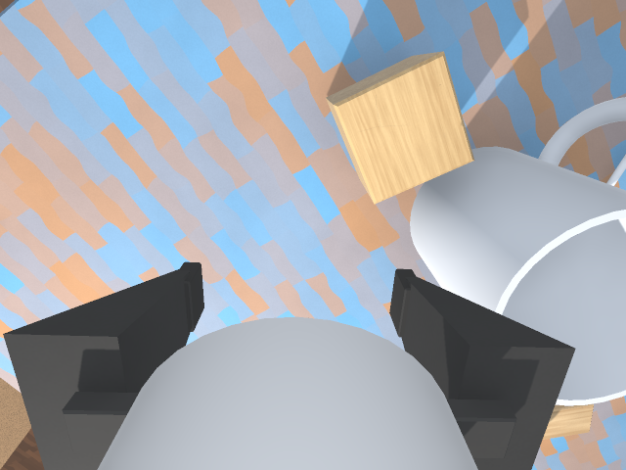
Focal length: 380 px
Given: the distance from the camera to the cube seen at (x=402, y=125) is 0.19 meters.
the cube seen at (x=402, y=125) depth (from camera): 0.19 meters
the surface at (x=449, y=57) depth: 0.231 meters
